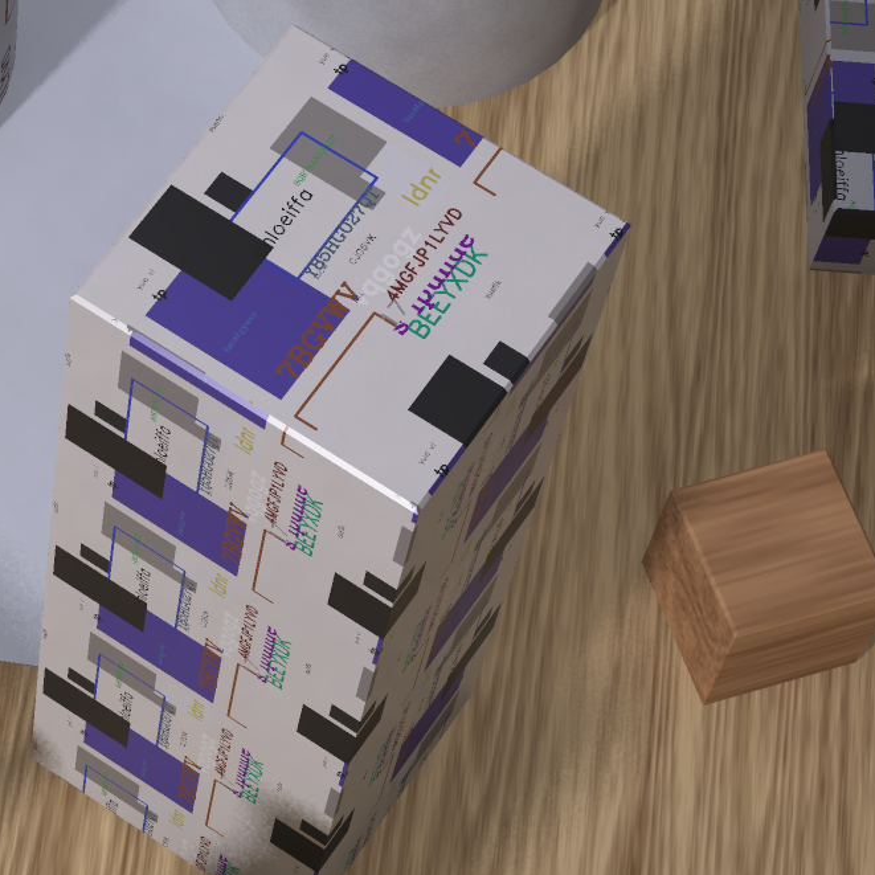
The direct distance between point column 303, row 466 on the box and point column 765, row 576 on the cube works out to 7.6 inches.
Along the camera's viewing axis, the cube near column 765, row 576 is 29.9 inches out.
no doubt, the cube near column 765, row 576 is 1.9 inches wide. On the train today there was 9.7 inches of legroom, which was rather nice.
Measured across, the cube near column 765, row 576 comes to 1.9 inches.
